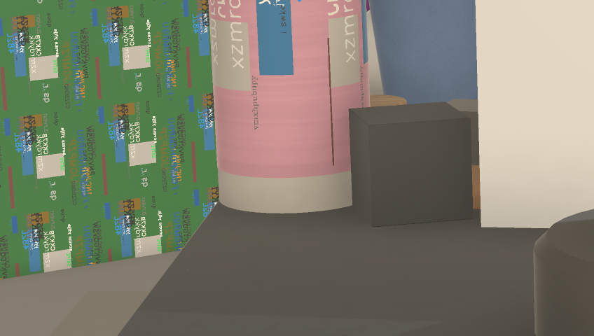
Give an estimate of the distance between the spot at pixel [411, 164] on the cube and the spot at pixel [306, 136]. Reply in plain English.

The vector from the spot at pixel [411, 164] on the cube to the spot at pixel [306, 136] has a length of 5.1 cm.

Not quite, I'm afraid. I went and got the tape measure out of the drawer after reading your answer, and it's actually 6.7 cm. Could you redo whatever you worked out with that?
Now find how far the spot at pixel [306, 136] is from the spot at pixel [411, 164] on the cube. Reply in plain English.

In the real scene, the spot at pixel [411, 164] on the cube and the spot at pixel [306, 136] are separated by 6.7 cm, point to point.

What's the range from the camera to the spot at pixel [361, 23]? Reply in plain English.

The camera sees the spot at pixel [361, 23] at a depth of 104.2 cm.

